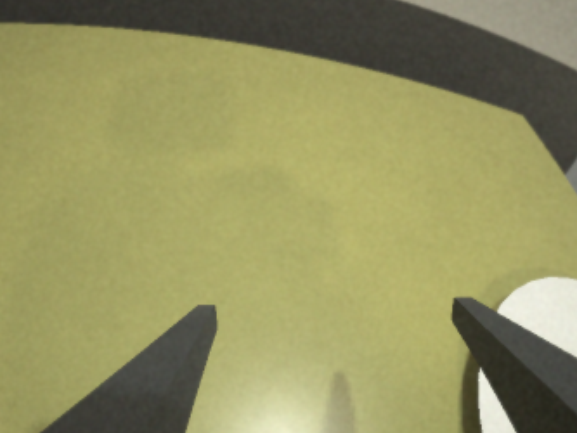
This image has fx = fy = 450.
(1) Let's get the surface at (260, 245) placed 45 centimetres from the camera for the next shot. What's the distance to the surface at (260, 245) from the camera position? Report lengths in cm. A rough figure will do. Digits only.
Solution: 28
